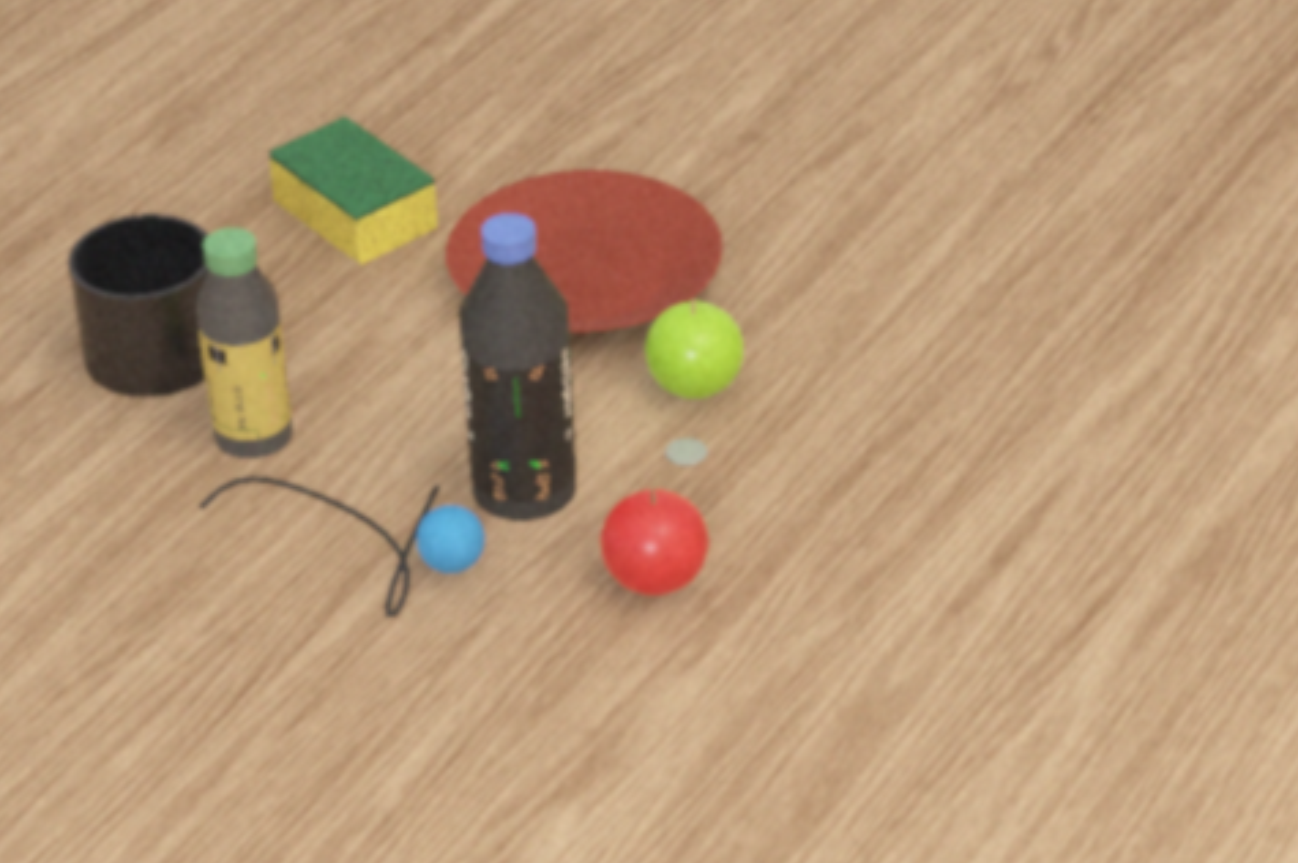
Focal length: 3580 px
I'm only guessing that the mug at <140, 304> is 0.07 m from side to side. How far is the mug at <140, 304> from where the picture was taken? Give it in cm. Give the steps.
Actual span ≈ 7.4 cm
Opposite edges: (75, 305), (195, 305)
Span in pixels = 195 - 75 = 120 px
Distance from the camera = focal length × actual span / span in pixels = 3580 × 7.4 / 120 = 220.8 cm
